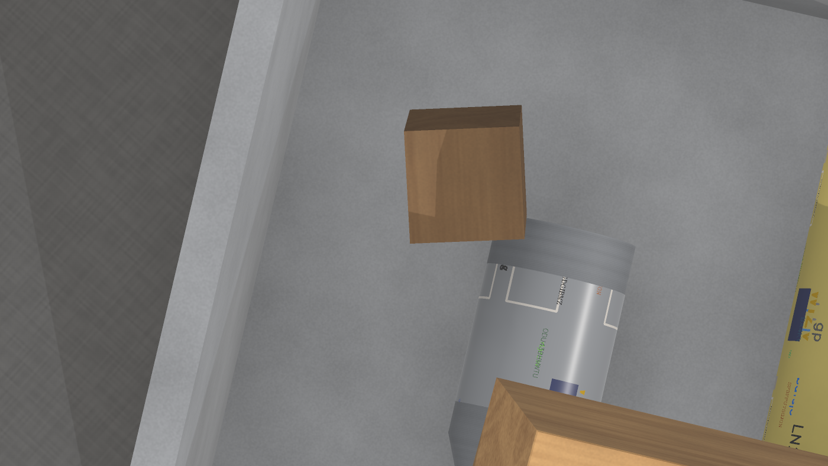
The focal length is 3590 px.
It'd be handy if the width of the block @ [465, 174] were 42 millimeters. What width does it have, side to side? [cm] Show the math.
Distance ~ 104.3 cm
Edge pixels: (406, 176), (524, 171)
Size in the image = sqrt((524 - 406)**2 + (176 - 171)**2) = 118 px
True size = distance * size in the image / focal length = 104.3 * 118 / 3590 = 3.4 cm
